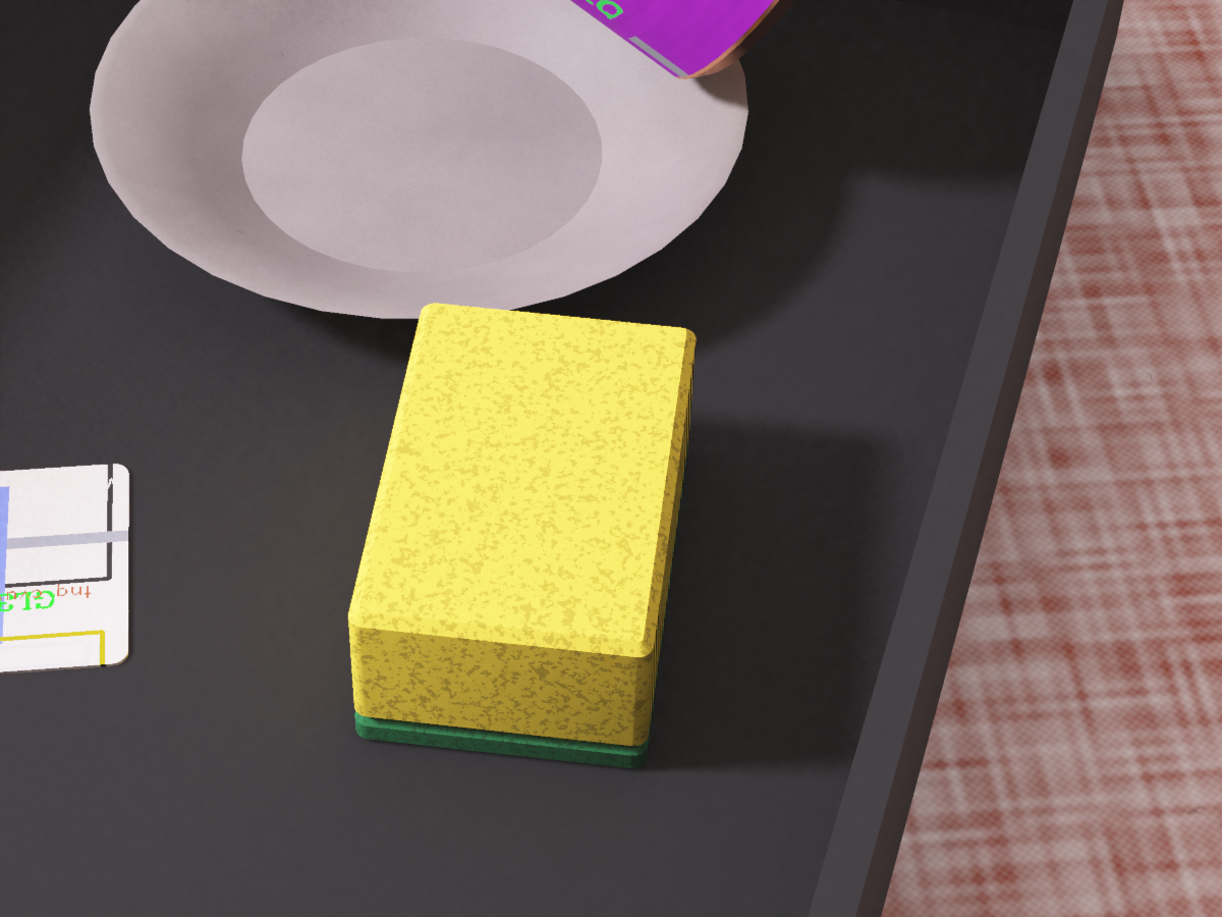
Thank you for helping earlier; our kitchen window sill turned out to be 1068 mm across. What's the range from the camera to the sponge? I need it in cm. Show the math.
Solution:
Real size ≈ 5.7 cm
Edges: (373, 513), (673, 553)
Apparent size = √((673 - 373)² + (553 - 513)²) = 303 px
Focal length ≈ 2730 px
Distance = focal length × real size / apparent size = 2730 × 5.7 / 303 = 51.4 cm
